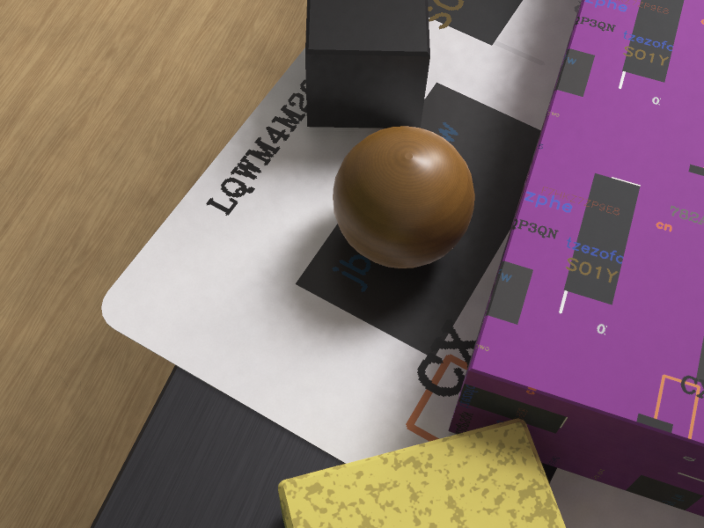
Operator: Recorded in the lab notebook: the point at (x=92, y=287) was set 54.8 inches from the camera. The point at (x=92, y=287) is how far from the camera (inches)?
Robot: 54.8
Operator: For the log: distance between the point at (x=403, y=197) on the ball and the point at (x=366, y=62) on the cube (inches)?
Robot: 3.5
